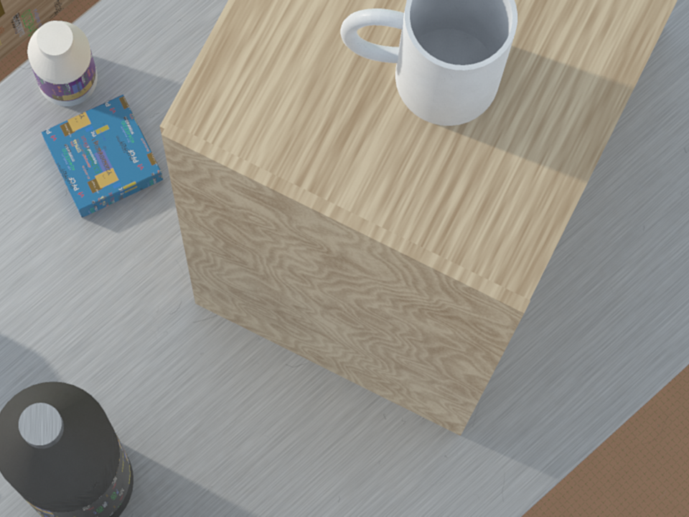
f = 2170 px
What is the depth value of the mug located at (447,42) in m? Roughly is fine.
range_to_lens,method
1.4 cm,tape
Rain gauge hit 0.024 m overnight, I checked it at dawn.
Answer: I think there's been a mix-up: it looks like 1.4 m, not 1.4 cm.
